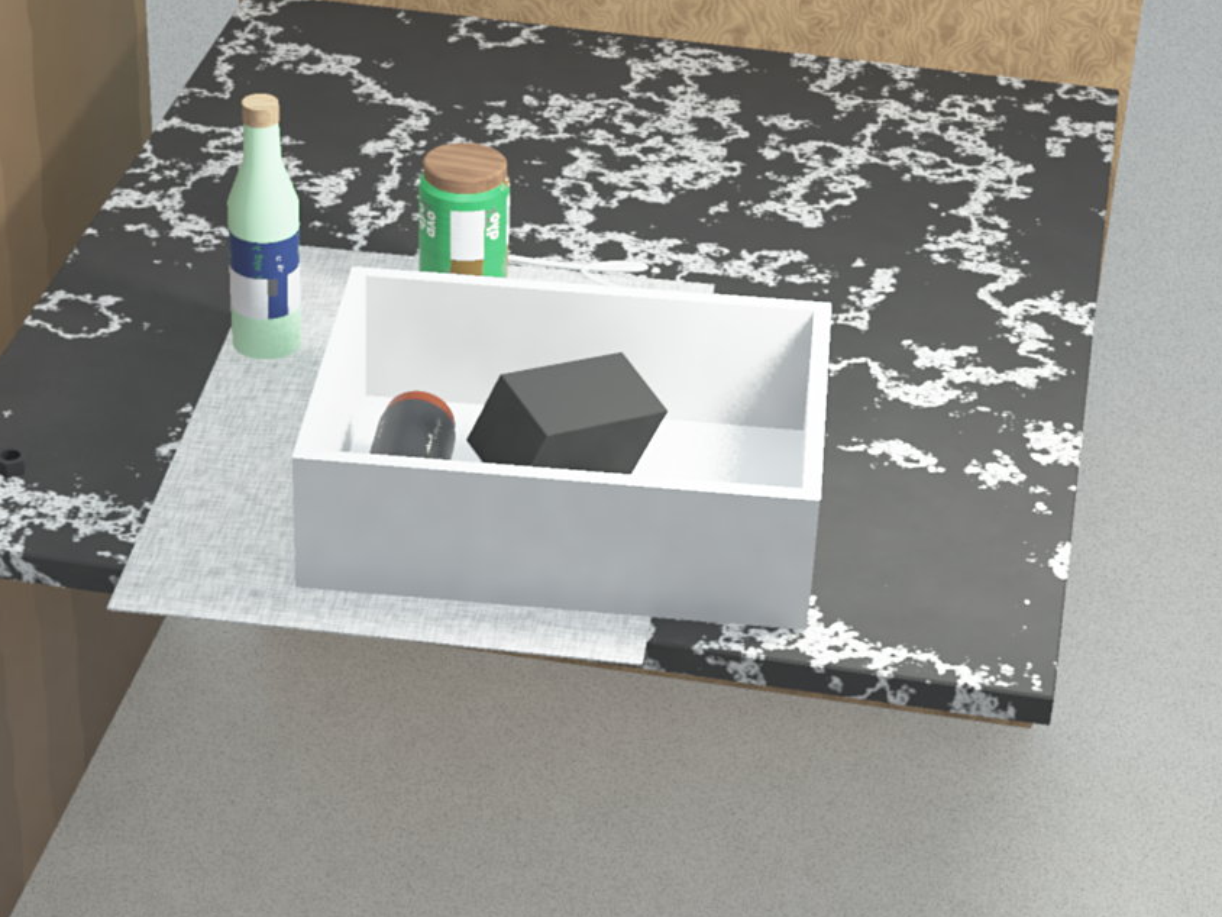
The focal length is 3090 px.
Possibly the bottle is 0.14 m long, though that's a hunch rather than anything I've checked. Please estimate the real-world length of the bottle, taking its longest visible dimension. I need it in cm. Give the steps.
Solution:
Distance ≈ 262.7 cm
Opposite edges: (259, 94), (267, 358)
Size in pixels = √((267 − 259)² + (358 − 94)²) = 264 px
Actual size = distance × size in pixels ÷ focal length = 262.7 × 264 ÷ 3090 = 22.4 cm
